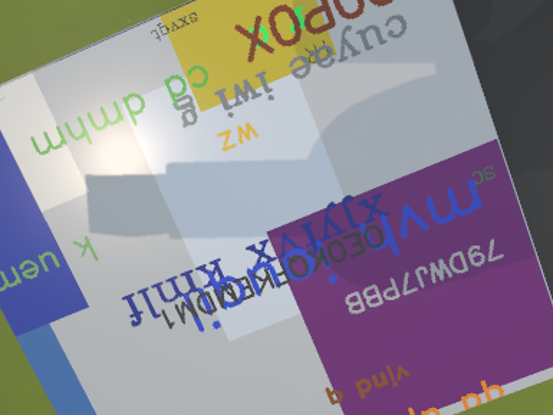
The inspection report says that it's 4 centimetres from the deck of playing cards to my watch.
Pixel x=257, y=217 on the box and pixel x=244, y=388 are 6 centimetres apart.
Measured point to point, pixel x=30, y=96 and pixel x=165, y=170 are 4 centimetres apart.
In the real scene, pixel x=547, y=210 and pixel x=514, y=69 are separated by 6 centimetres, point to point.
